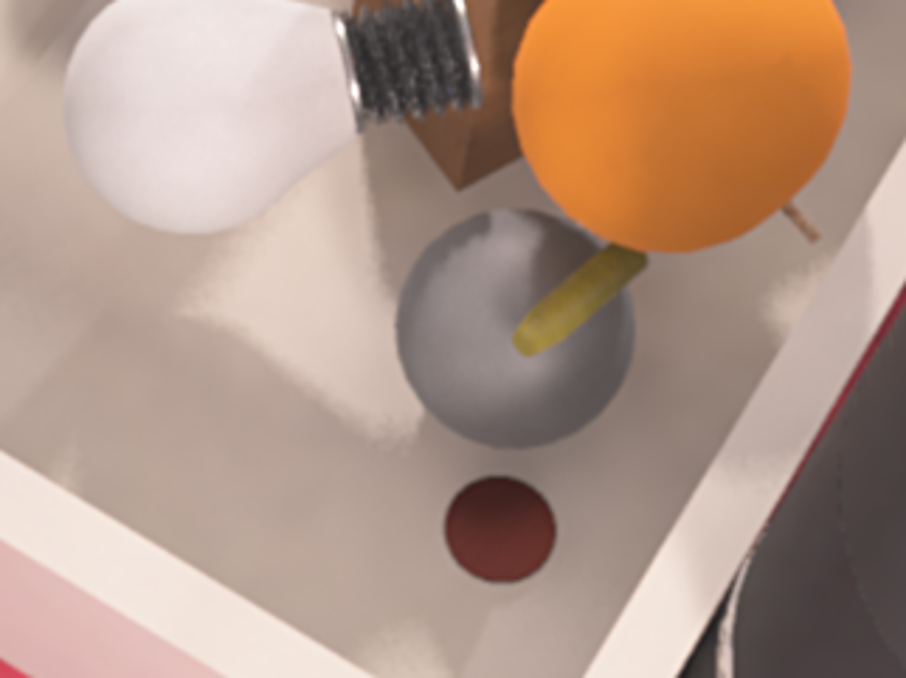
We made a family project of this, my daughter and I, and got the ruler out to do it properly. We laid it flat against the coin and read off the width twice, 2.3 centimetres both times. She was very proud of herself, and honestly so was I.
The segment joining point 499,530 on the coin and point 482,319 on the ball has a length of 5.1 centimetres.
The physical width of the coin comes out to 2.3 centimetres.
